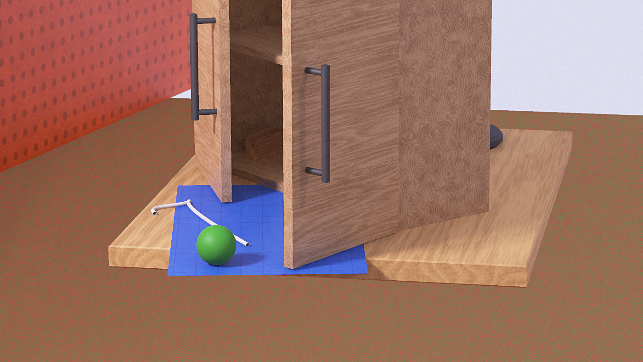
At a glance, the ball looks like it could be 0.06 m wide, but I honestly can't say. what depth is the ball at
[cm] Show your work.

Physical span ≈ 4.9 cm
Endpoints: (196, 244), (236, 244)
Span in pixels = 236 - 196 = 40 px
Focal length ≈ 2410 px
Distance = focal length × physical span / span in pixels = 2410 × 4.9 / 40 = 295.2 cm
